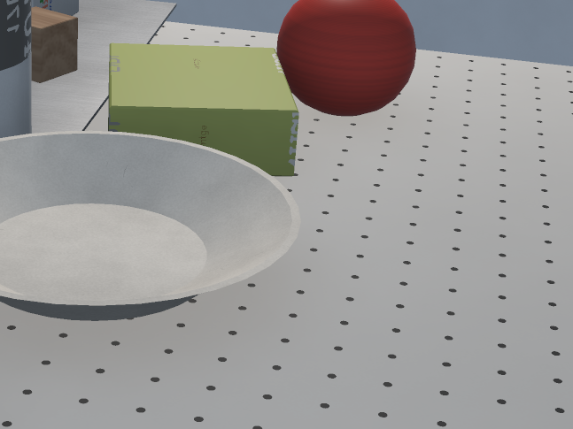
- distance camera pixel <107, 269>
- Approximately 17 inches.
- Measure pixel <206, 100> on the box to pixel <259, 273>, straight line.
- Approximately 4 inches.
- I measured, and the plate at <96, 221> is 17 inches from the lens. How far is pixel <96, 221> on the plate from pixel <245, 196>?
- Approximately 2 inches.
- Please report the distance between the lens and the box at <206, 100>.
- Approximately 19 inches.
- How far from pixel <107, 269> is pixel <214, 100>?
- Approximately 4 inches.
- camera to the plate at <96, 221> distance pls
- 17 inches.
